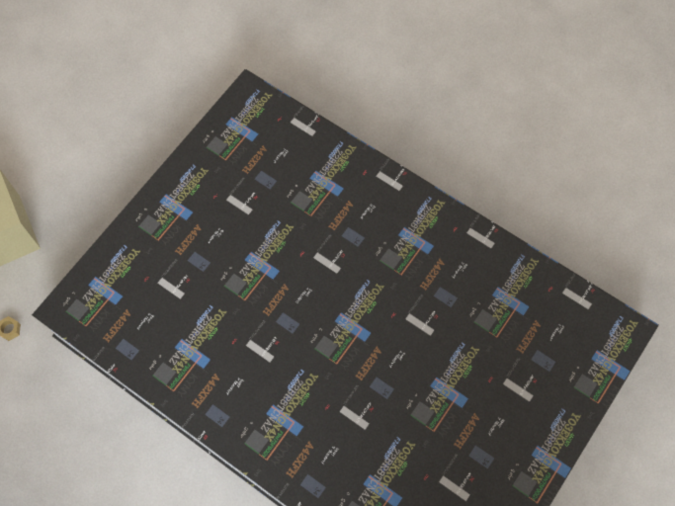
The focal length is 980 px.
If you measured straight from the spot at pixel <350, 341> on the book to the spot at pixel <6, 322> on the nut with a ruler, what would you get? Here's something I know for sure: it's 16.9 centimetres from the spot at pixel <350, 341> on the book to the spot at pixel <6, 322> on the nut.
16.9 centimetres.
